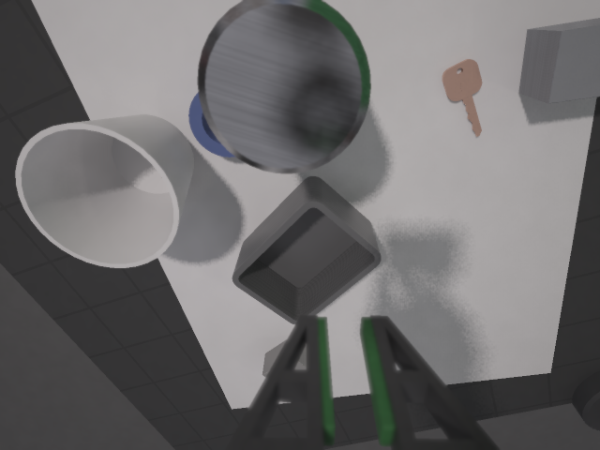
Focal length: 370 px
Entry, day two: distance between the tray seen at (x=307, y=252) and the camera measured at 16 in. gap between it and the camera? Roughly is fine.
16 in

